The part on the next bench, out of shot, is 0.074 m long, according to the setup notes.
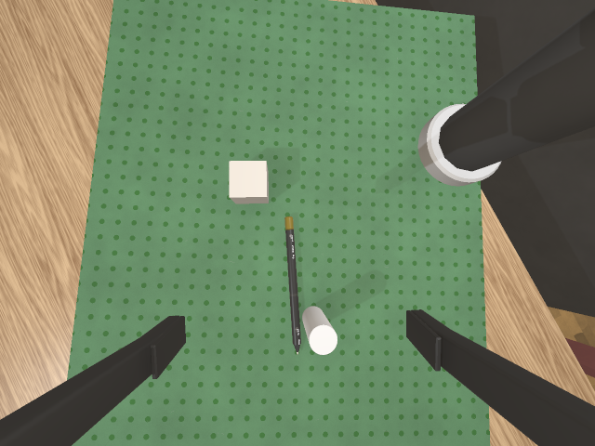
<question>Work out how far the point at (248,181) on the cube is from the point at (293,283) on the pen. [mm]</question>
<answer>111</answer>
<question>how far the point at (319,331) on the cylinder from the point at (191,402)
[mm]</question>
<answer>159</answer>
